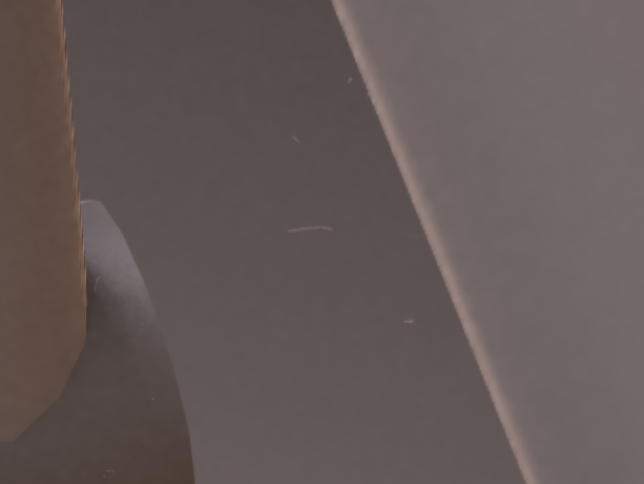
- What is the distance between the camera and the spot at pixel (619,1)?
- About 22.6cm.
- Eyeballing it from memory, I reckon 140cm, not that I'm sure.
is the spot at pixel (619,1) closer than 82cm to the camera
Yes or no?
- Yes.
